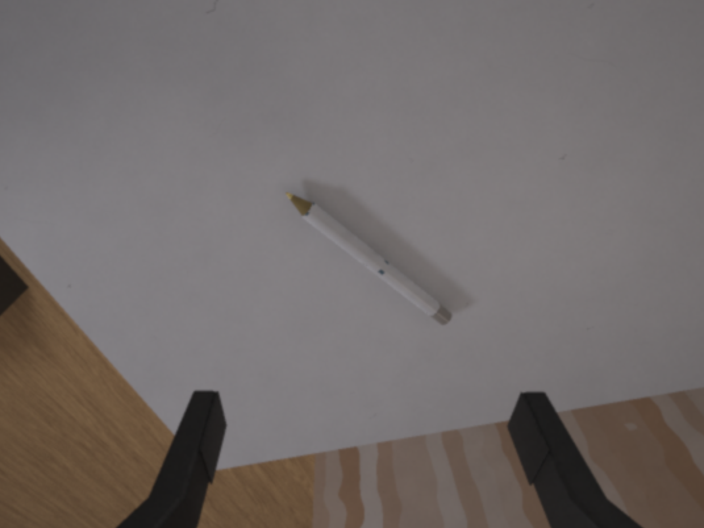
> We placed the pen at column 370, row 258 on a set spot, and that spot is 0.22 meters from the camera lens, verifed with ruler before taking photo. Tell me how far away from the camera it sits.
0.22 meters
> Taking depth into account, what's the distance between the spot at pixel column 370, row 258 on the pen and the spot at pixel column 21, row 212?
0.18 meters
